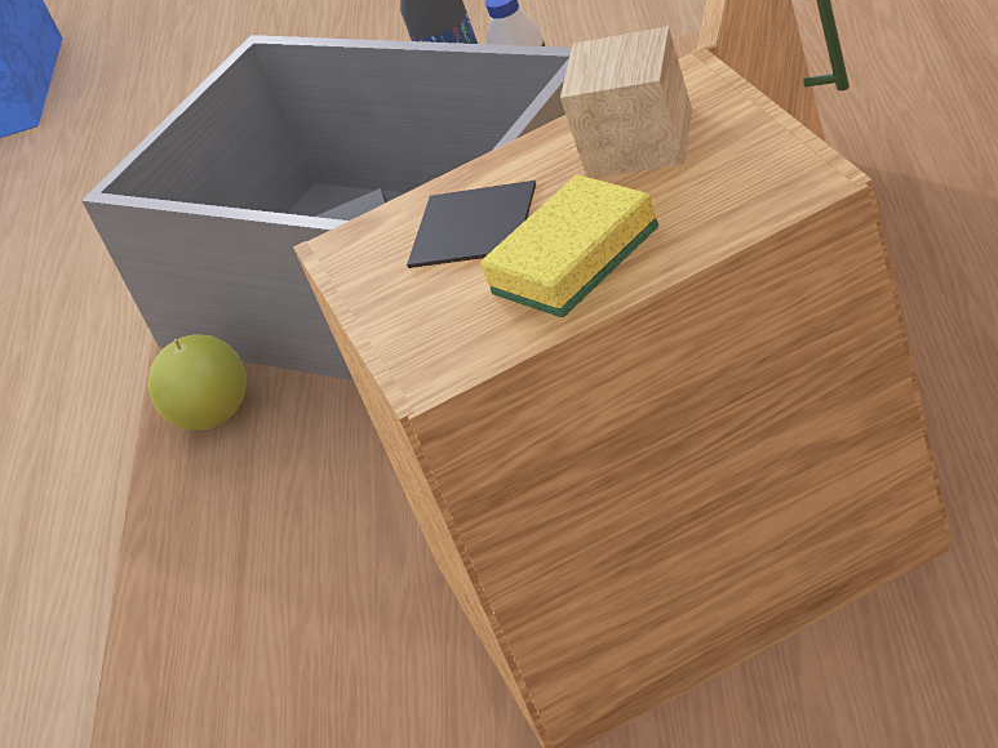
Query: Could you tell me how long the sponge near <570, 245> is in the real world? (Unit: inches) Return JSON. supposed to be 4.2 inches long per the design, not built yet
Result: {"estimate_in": 3.8}
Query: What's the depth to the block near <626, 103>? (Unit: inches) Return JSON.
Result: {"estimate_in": 43.9}
